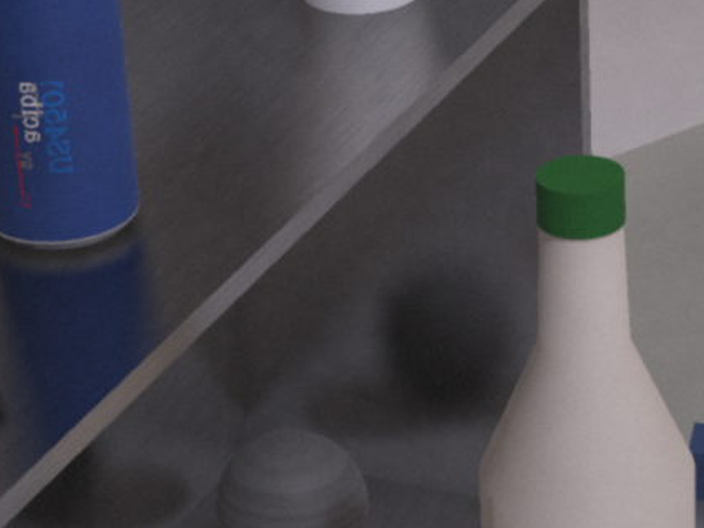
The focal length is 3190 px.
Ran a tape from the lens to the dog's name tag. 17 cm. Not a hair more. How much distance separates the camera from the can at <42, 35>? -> 104.3 cm.
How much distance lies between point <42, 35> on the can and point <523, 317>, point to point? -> The distance is about 40.4 cm.
